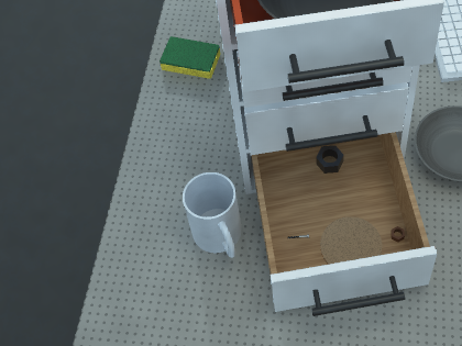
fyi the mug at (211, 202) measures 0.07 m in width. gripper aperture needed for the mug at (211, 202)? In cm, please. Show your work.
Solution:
Actual span = 7.0 cm (your figure)
Answer: 7.0 cm
